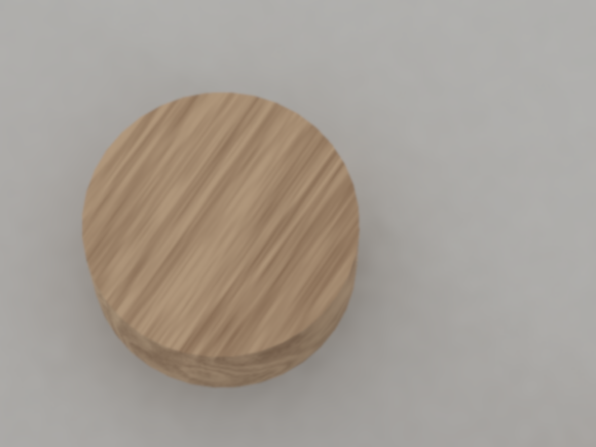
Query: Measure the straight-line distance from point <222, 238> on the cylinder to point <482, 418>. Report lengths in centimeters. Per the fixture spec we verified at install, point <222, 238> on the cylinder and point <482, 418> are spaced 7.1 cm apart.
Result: 7.1 cm.
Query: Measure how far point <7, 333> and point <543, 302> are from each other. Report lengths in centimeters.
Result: About 11.9 cm.
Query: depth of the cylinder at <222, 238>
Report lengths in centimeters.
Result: About 54.5 cm.
